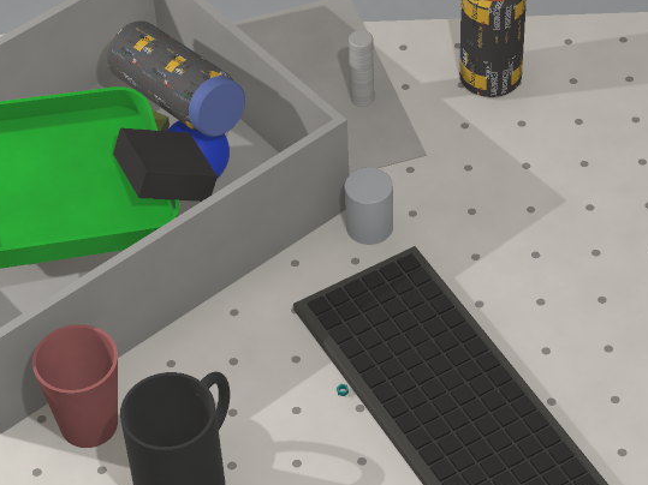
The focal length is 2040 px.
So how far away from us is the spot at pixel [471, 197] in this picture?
194 cm
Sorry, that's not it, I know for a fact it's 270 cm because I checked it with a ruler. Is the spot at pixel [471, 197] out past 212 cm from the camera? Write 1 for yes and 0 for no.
1
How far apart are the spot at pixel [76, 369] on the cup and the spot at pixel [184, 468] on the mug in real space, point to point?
24 cm
